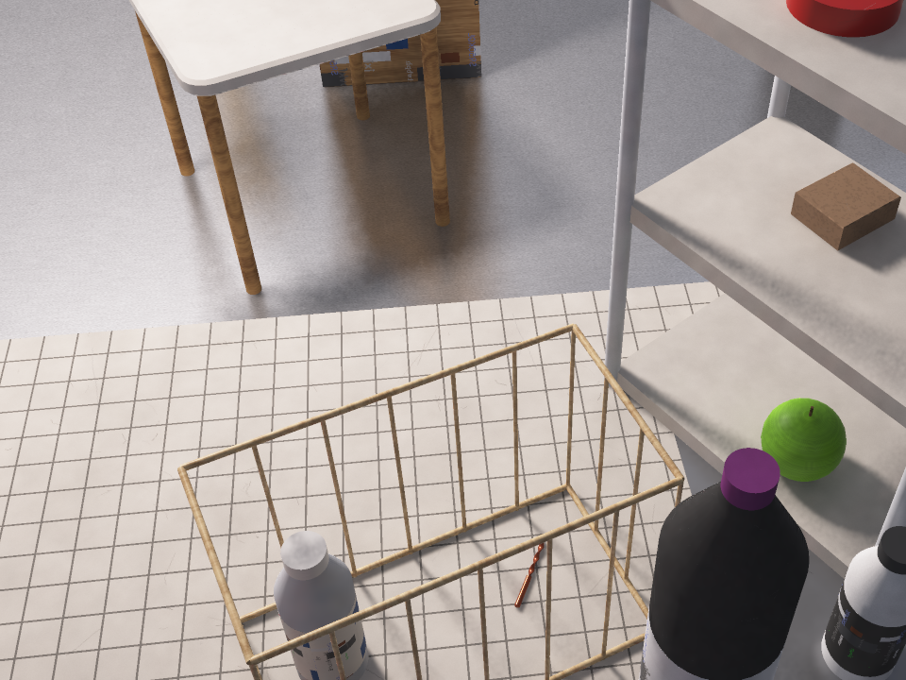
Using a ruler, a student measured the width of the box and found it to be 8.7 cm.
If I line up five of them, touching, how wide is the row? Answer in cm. 43.5cm
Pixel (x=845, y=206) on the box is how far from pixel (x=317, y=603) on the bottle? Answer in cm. 61.1cm
